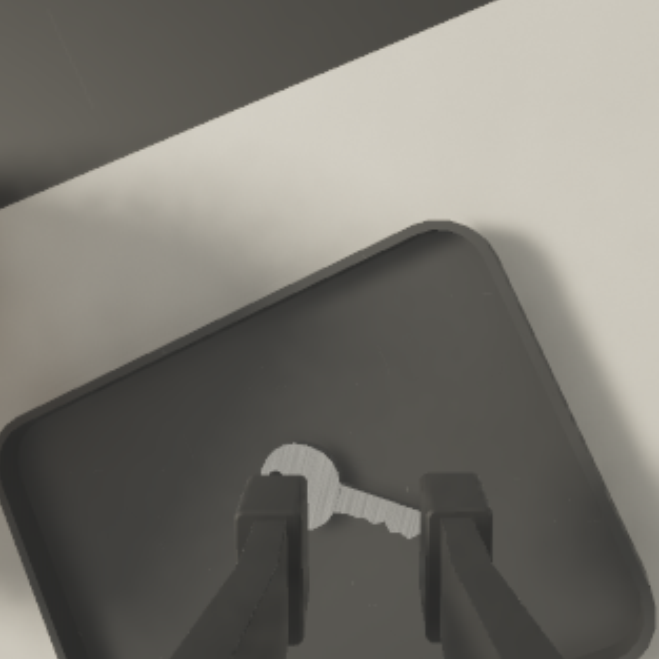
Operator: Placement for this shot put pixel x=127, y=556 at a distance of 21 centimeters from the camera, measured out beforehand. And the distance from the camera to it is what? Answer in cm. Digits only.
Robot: 21
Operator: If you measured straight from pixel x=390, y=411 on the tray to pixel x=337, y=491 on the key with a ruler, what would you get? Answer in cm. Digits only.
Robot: 2.2
